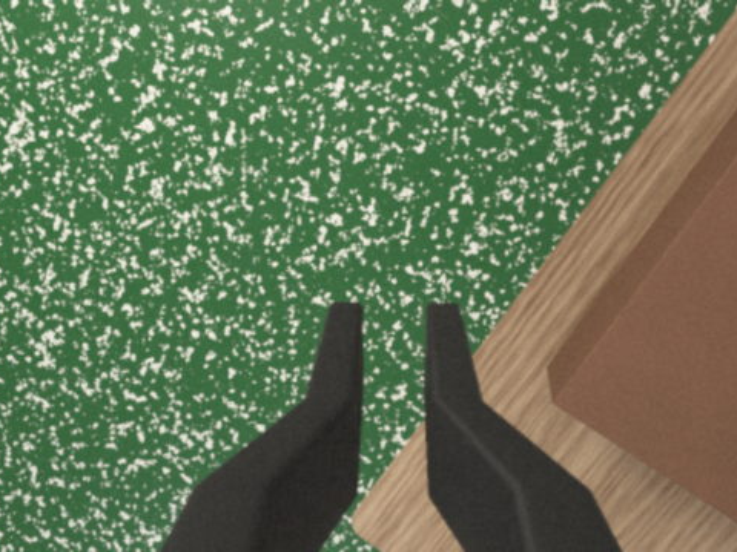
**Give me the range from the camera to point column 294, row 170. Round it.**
around 41 cm

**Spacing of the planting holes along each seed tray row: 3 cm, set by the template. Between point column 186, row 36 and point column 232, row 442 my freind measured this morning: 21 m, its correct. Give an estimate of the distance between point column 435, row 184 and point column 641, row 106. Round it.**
around 10 cm

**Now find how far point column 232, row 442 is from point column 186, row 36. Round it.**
Roughly 21 cm. The 21 m figure must have the wrong number or unit.

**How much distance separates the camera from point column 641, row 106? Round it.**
around 37 cm

